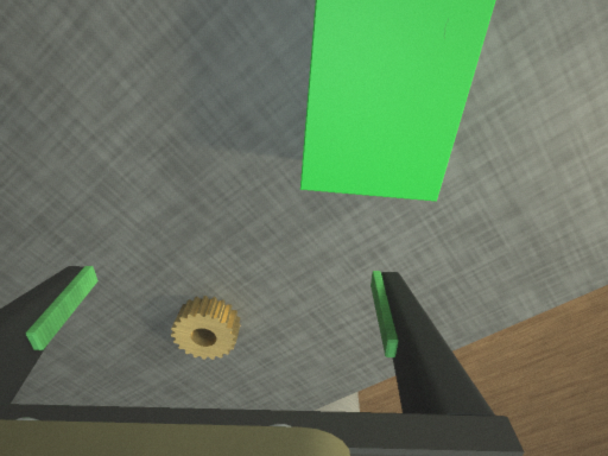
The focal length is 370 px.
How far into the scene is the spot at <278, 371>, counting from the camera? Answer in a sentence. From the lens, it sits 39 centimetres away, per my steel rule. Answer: Measured from the camera, the spot at <278, 371> is 39 centimetres away.
